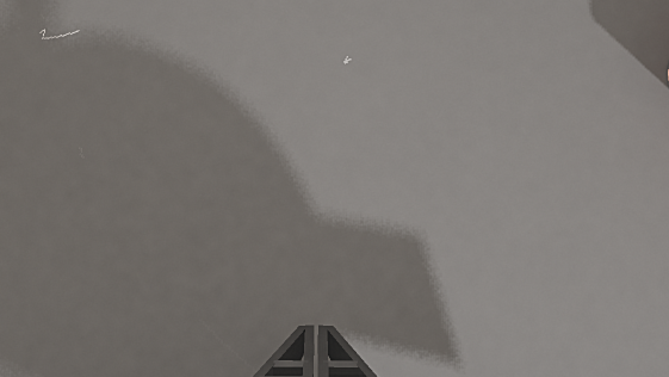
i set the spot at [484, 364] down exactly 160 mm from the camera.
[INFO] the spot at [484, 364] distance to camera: 160 mm
